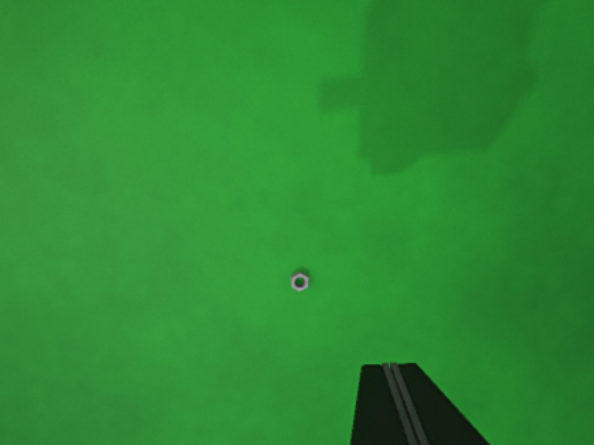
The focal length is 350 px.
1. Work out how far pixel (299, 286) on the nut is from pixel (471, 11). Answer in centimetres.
Measured in 3D, the distance from pixel (299, 286) on the nut to pixel (471, 11) is 18.1 cm.
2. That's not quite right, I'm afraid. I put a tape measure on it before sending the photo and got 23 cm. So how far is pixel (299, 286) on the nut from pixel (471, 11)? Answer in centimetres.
Going straight from pixel (299, 286) on the nut to pixel (471, 11) covers 23 cm.
